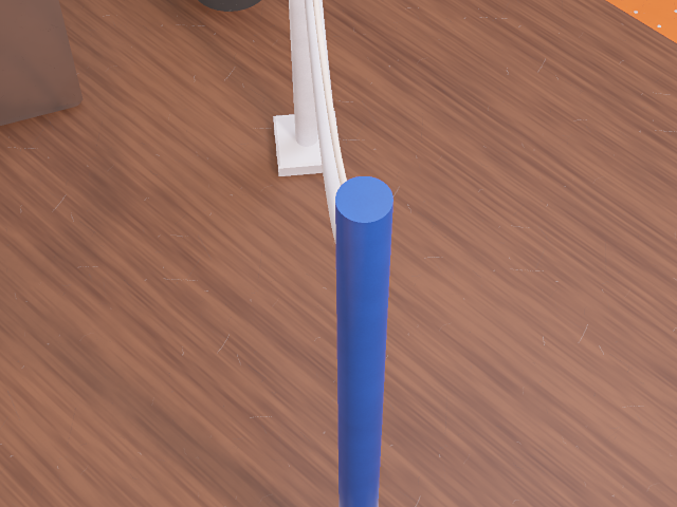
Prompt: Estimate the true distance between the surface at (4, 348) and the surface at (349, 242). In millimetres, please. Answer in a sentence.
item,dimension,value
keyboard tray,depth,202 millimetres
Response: The segment joining the surface at (4, 348) and the surface at (349, 242) has a length of 536 millimetres.

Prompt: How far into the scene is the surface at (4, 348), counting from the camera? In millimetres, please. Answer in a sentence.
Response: Relative to the camera, the surface at (4, 348) sits at a depth of 1017 millimetres.

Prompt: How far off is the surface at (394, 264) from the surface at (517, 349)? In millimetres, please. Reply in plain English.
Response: Straight-line distance, the surface at (517, 349) to the surface at (394, 264): 123 millimetres.

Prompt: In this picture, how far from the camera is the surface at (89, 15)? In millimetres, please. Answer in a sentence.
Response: The camera is separated from the surface at (89, 15) by 1216 millimetres.

